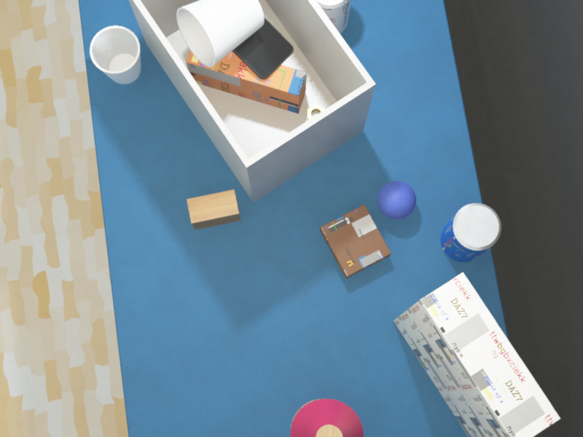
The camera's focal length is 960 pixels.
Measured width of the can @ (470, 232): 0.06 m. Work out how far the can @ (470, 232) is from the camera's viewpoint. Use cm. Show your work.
Physical span ≈ 6.0 cm (as stated)
Edges: (453, 216), (486, 249)
Span in the image = √((486 − 453)² + (249 − 216)²) = 47 px
Depth = focal length × physical span ÷ span in the image = 960 × 6.0 ÷ 47 = 122.6 cm
